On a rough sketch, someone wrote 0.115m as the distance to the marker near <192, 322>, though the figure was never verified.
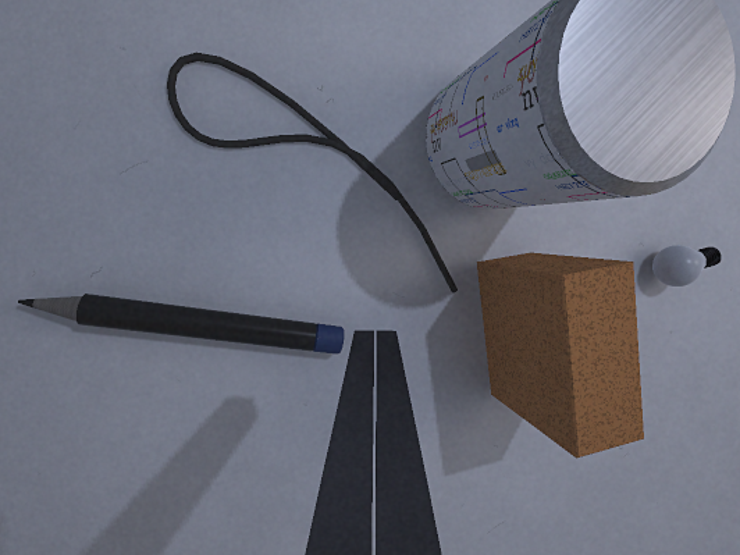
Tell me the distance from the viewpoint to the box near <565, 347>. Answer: 0.183m
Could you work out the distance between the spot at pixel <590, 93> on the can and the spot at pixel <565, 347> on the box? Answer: 0.098m
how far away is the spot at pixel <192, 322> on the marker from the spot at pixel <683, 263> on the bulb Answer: 0.268m
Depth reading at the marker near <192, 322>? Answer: 0.209m
